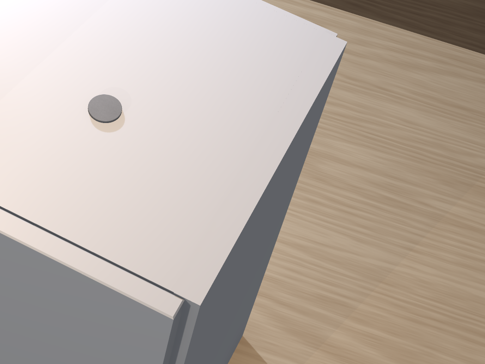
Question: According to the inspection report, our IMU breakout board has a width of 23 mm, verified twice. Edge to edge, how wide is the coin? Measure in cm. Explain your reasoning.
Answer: Distance ≈ 71.9 cm
Edge pixels: (87, 108), (121, 108)
Size in the image = 121 - 87 = 34 px
Focal length ≈ 1170 px
Physical size = distance · size in the image / focal length = 71.9 · 34 / 1170 = 2.1 cm
